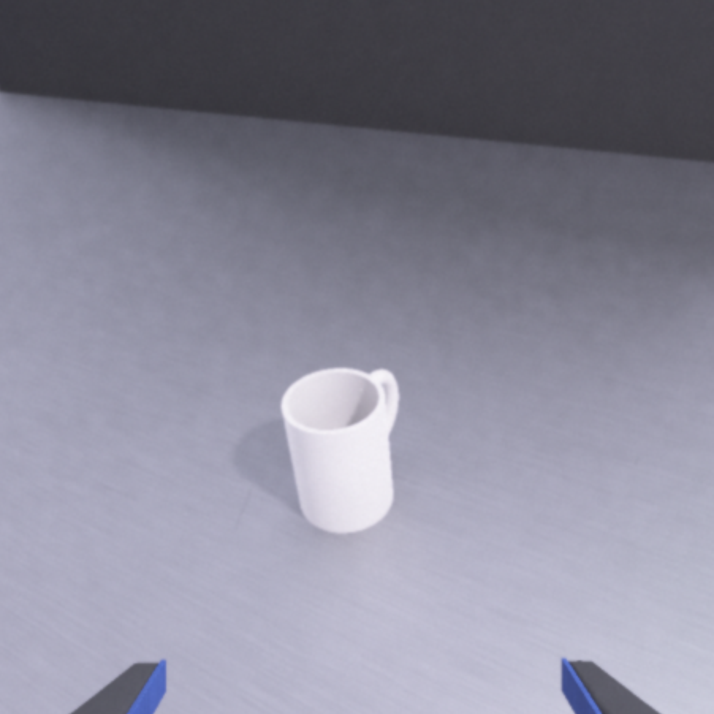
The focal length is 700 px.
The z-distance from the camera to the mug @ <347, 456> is 433 mm.
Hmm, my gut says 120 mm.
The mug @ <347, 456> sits 433 mm from the camera.
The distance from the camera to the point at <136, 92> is 1434 mm.
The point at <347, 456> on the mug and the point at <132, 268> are 503 mm apart.
